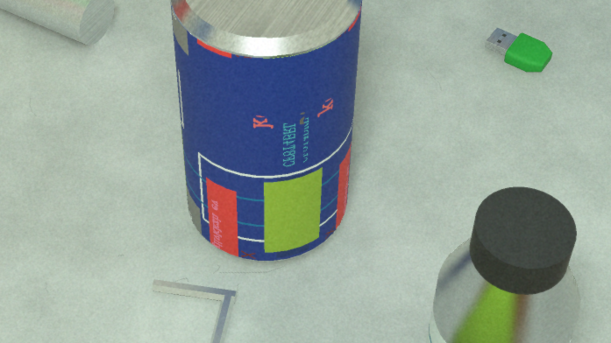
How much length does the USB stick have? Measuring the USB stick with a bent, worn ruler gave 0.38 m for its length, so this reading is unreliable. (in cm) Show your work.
Distance from the camera ≈ 53.7 cm
Endpoints: (489, 36), (547, 62)
Span in pixels = sqrt((547 - 489)^2 + (62 - 36)^2) = 64 px
Focal length ≈ 1130 px
Real span = distance from the camera * span in pixels / focal length = 53.7 * 64 / 1130 = 3.0 cm
